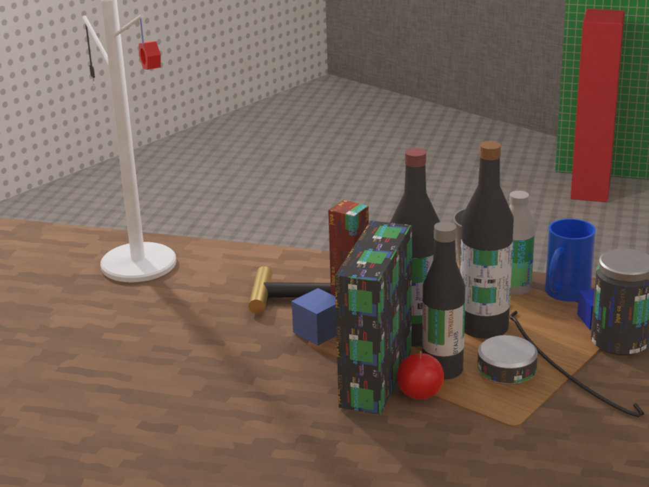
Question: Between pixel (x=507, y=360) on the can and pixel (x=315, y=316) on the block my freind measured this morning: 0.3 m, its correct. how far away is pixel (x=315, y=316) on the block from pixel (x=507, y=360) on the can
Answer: 0.3 m.

